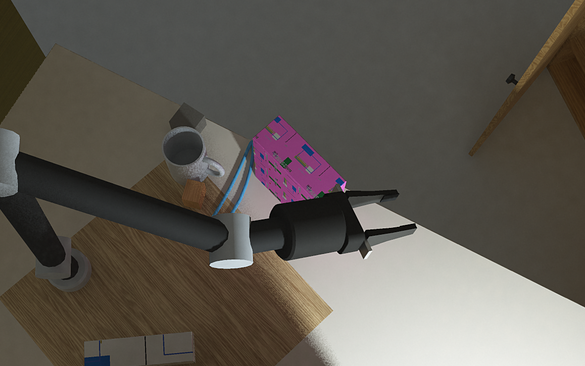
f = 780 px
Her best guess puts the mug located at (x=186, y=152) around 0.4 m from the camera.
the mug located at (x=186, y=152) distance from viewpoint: 1.4 m
